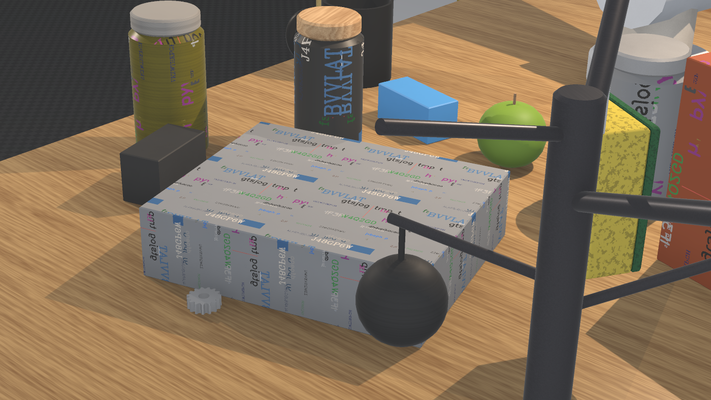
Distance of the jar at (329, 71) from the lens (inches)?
40 in from the camera.
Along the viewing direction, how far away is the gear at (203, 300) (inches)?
It's about 32 in away.
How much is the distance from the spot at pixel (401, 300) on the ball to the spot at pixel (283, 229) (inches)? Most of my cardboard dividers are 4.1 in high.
About 8 in.
